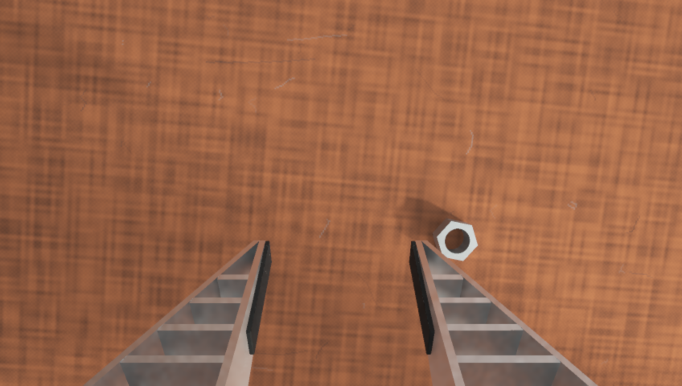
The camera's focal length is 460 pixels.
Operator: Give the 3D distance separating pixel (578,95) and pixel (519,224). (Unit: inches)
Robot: Roughly 2 inches.
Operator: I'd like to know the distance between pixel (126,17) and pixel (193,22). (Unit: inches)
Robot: Roughly 0.9 inches.
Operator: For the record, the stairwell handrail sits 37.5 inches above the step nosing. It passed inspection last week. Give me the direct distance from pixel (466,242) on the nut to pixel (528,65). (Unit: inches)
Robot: Roughly 2.6 inches.
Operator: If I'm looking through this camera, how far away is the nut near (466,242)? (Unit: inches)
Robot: Roughly 6.4 inches.
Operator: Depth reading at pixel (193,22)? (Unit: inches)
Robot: Roughly 6.1 inches.
